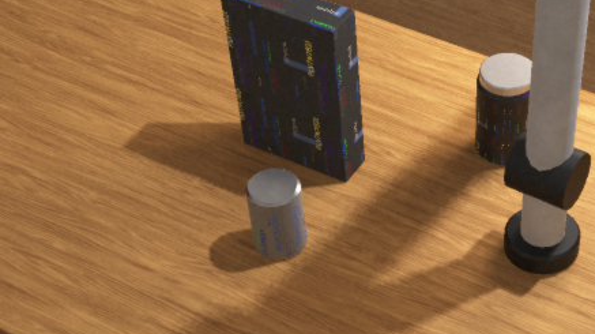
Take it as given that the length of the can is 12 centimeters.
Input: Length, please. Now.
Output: 12 centimeters
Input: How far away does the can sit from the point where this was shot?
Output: 167 centimeters
